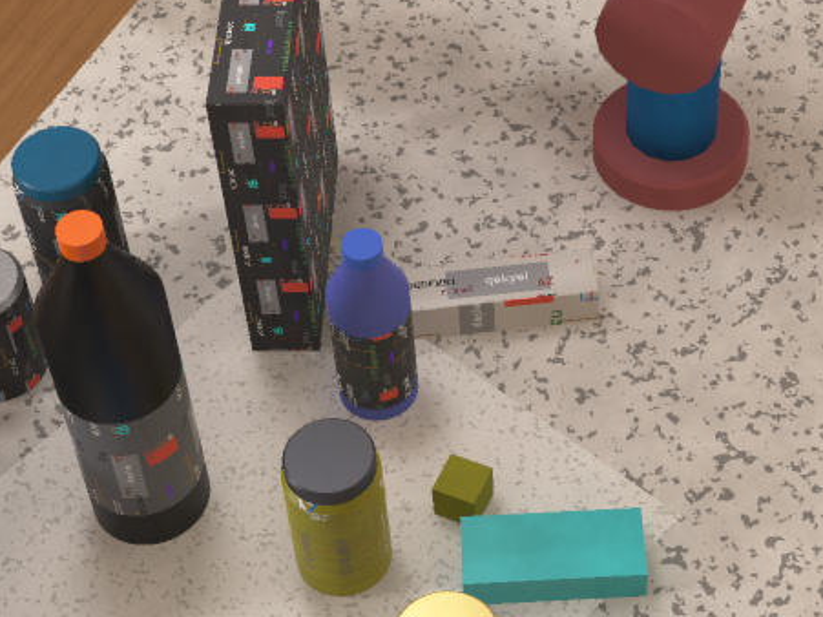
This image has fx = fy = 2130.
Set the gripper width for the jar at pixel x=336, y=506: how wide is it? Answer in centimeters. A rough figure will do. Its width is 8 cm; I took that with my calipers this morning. 8 cm
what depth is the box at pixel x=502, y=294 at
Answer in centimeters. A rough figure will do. 198 cm
